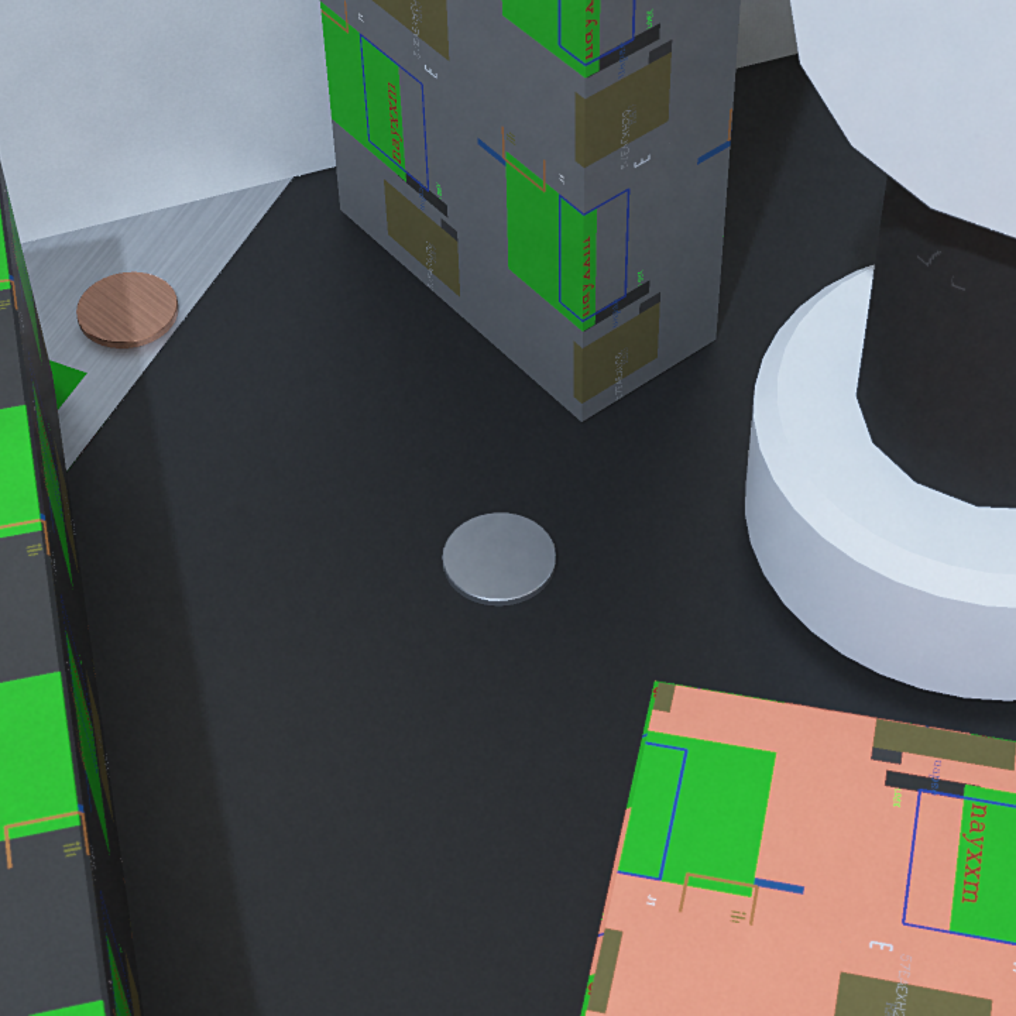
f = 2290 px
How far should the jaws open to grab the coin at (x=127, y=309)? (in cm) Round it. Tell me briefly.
In reality, the coin at (x=127, y=309) is 2 cm wide.
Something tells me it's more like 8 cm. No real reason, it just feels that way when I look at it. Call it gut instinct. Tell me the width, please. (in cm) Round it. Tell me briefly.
The span of the coin at (x=127, y=309) from edge to edge is 2 cm.
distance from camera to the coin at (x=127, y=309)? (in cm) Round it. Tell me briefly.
The distance between the lens and the coin at (x=127, y=309) is 49 cm.
